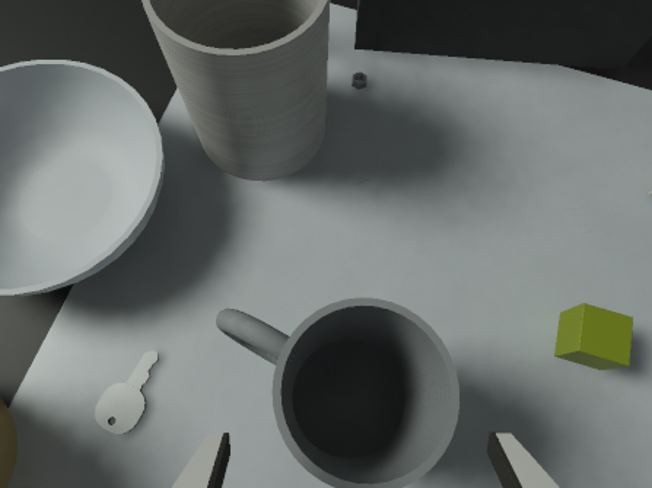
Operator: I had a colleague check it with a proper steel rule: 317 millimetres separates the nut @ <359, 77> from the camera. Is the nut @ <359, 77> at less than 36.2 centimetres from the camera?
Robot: Yes.
